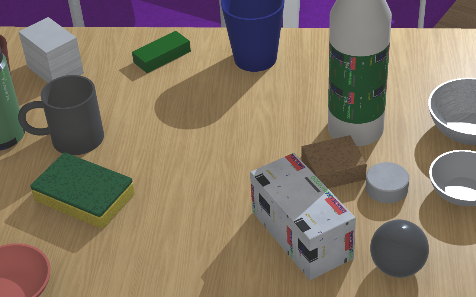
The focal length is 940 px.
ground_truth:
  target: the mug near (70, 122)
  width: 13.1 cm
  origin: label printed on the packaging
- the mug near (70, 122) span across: 13.1 cm
